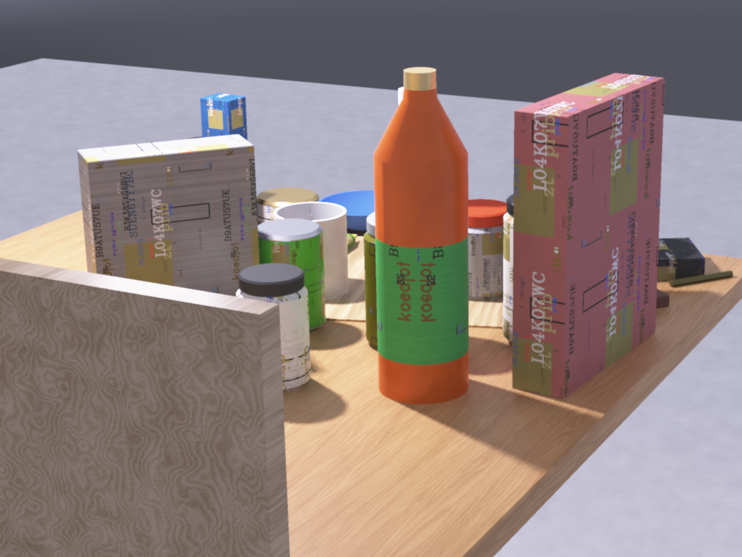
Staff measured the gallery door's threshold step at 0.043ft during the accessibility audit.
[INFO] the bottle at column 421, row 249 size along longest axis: 1ft
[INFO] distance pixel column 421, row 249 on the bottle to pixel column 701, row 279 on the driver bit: 1.6ft
